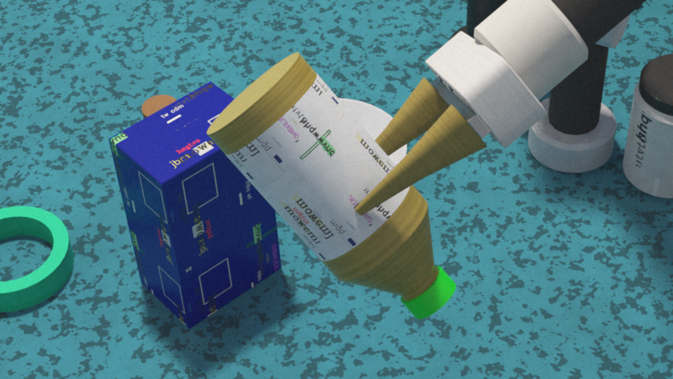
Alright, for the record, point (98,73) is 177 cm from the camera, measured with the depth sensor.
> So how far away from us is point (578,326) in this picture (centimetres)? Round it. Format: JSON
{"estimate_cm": 141}
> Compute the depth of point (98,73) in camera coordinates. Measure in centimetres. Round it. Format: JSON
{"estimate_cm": 177}
